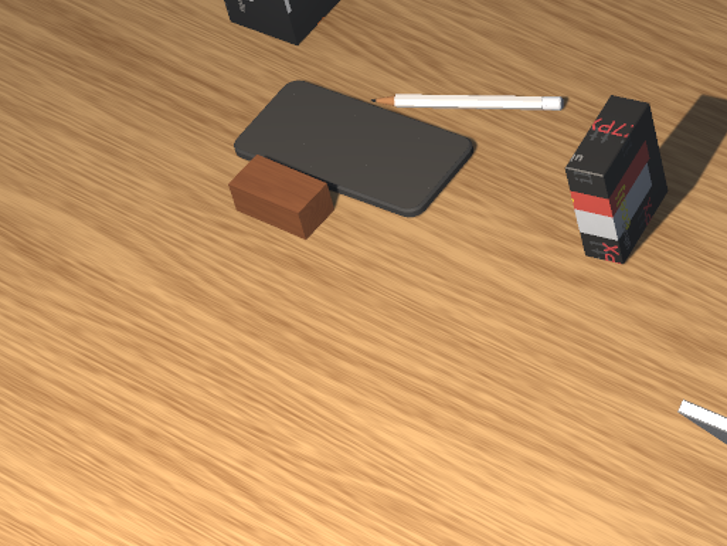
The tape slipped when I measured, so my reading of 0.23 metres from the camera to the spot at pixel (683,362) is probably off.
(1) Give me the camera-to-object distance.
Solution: 2.62 metres
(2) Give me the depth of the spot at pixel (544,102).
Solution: 2.8 metres
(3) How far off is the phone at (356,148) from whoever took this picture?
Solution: 2.81 metres
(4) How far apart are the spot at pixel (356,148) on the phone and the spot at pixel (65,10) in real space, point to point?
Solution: 0.29 metres
